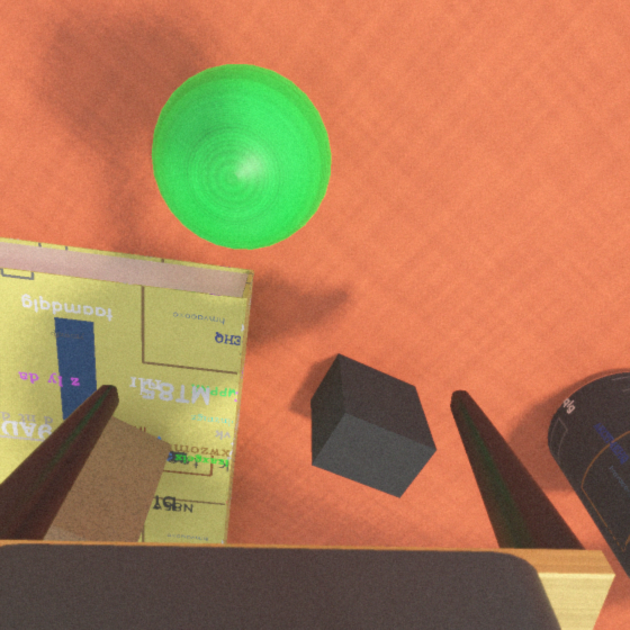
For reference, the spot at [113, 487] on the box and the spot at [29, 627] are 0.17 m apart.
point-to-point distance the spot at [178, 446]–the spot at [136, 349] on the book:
0.07 m
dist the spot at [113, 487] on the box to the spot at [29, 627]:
0.17 m
